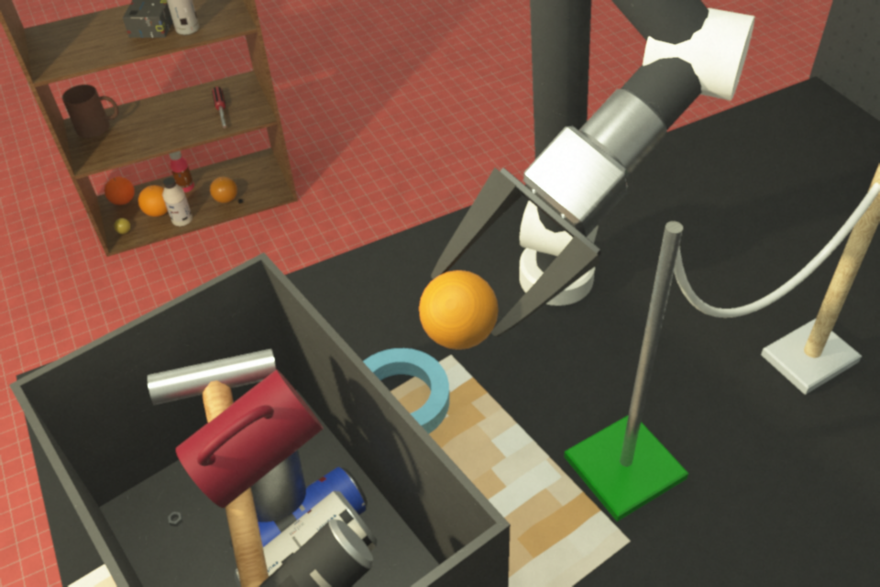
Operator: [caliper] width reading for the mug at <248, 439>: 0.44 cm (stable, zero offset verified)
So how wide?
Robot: Roughly 6.5 cm. The 0.44 cm figure must have the wrong number or unit.
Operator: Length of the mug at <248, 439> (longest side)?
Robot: approx. 11.1 cm
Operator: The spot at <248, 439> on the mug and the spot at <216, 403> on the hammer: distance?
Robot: approx. 6 cm
